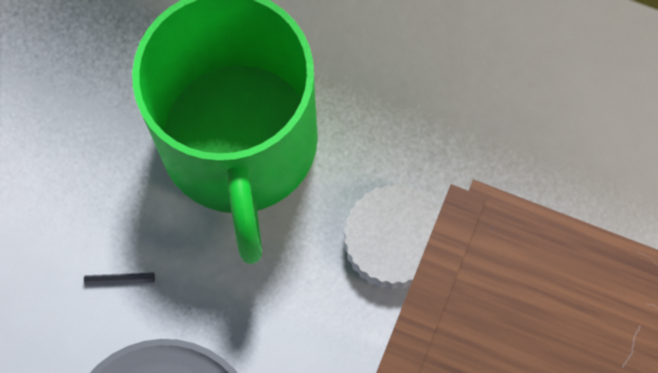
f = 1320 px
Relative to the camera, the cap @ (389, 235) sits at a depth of 0.638 m.
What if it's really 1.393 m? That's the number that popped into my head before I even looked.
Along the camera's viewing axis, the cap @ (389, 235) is 0.638 m out.
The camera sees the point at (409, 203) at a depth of 0.642 m.
